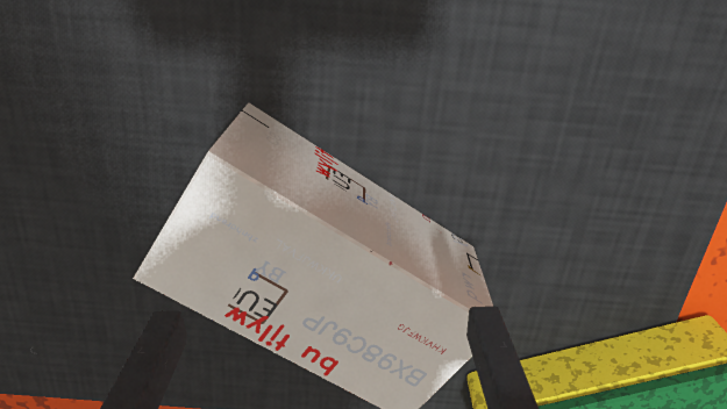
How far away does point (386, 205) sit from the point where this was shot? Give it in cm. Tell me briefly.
Maybe 18 cm.
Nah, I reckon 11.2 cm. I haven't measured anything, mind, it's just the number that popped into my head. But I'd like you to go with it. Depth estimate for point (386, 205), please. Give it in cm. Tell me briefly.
It's about 18 cm away.
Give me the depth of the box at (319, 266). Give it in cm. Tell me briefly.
Roughly 14.8 cm from the viewpoint.
